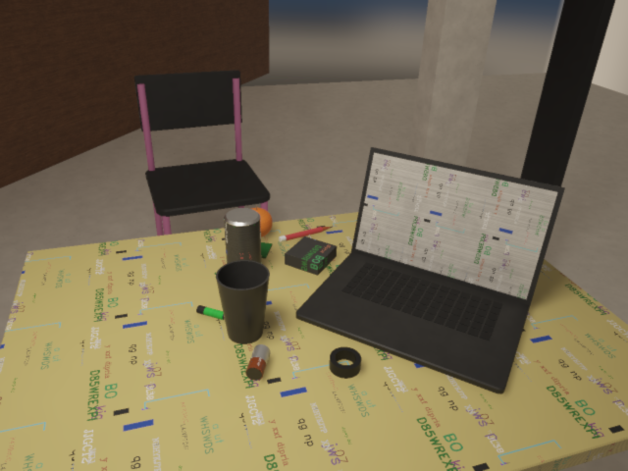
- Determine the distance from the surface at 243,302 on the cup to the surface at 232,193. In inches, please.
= 51.9
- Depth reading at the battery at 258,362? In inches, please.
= 30.2
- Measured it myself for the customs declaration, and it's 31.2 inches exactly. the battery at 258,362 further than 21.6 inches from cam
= yes
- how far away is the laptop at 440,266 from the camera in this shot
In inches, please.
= 40.3
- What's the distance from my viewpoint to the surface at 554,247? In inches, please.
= 109.4
